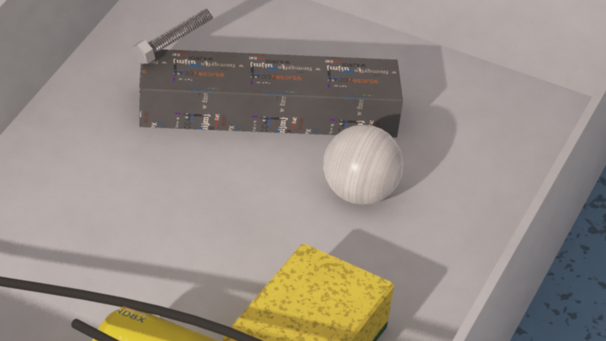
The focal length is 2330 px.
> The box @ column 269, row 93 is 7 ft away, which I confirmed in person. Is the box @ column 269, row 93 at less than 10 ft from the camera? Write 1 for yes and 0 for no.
1
